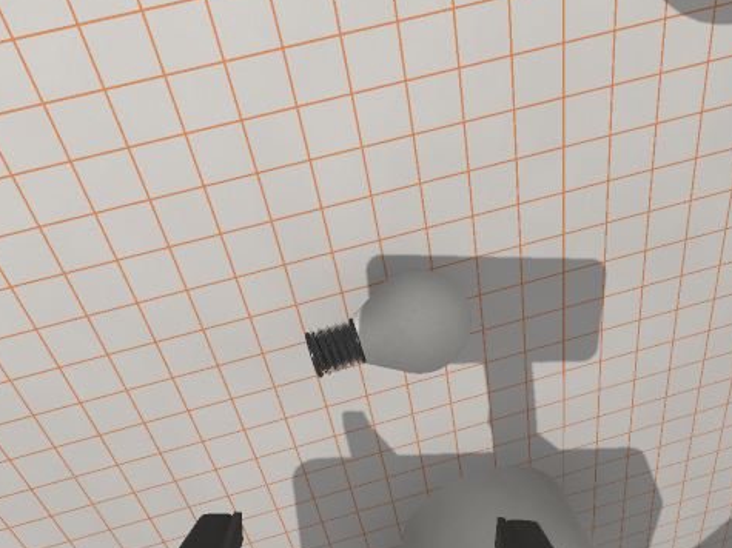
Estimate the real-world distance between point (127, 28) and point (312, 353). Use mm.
89 mm.
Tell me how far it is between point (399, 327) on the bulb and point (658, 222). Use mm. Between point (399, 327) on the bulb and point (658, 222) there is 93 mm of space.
93 mm.
